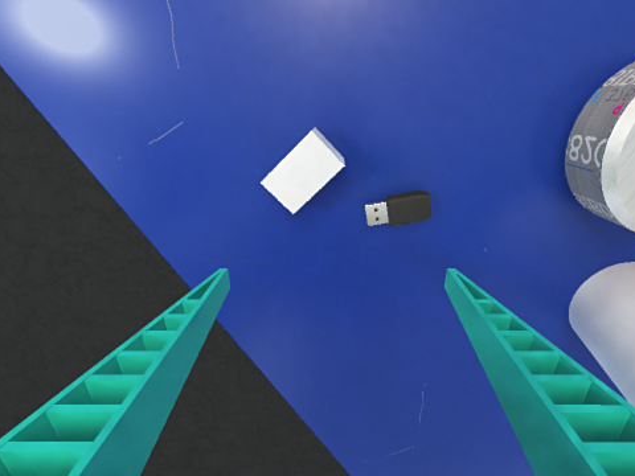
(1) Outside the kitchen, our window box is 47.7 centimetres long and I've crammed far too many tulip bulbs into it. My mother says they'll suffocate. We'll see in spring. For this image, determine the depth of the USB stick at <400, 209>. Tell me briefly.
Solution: Somewhere near 18 centimetres.
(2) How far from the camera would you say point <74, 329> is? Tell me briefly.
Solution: Looks like 102 centimetres.
